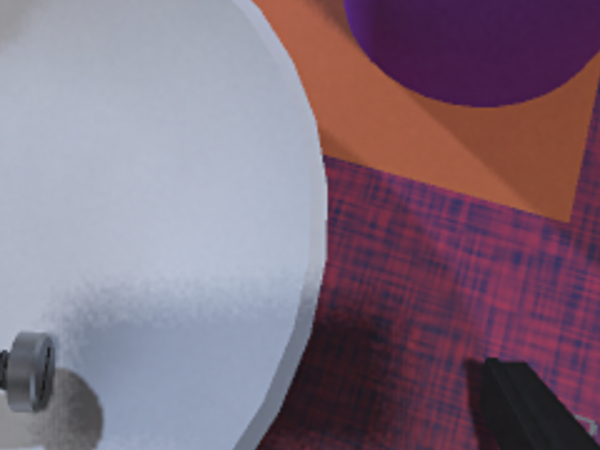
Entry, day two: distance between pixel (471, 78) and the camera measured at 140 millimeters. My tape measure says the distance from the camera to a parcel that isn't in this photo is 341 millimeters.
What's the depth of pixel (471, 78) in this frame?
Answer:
140 millimeters.
